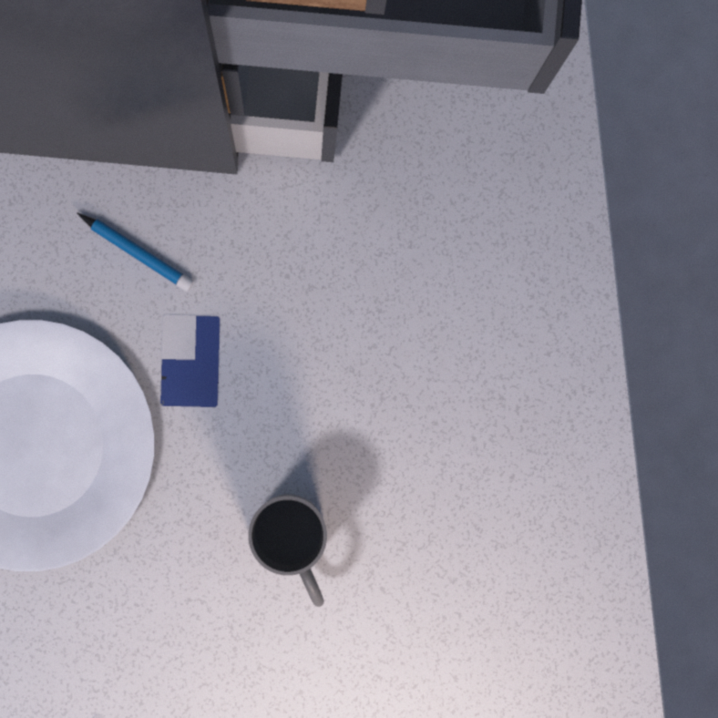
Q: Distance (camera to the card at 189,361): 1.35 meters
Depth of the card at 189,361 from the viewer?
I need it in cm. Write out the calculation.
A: Distance = 135.0 cm (your figure)
Answer: 135.0 cm
